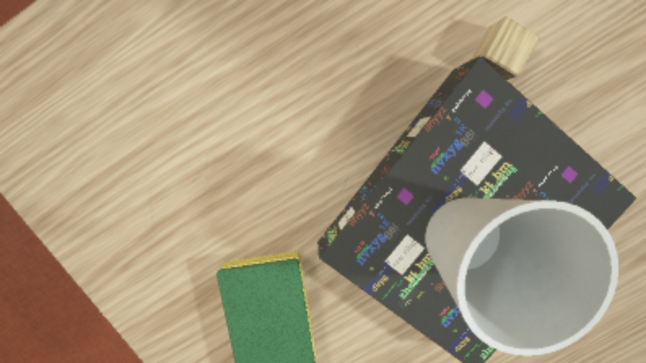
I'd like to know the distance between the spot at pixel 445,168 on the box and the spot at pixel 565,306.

0.099 m

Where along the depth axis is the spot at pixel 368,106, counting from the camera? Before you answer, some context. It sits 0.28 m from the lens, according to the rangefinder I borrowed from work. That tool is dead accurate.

0.28 m

